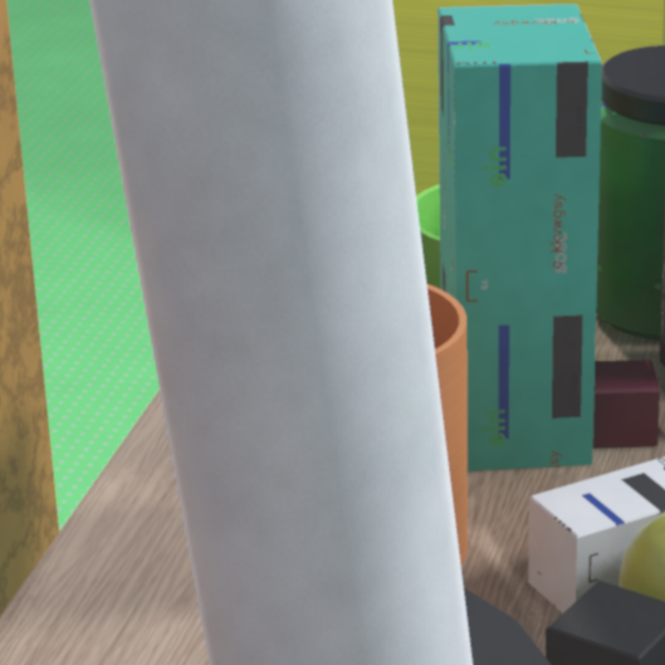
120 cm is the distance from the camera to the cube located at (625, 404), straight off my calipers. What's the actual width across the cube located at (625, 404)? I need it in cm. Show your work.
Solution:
Distance ≈ 120.0 cm, as given
Edge pixels: (593, 404), (659, 404)
Apparent size = 659 - 593 = 66 px
Focal length ≈ 2530 px
True size = distance · apparent size / focal length = 120.0 · 66 / 2530 = 3.1 cm
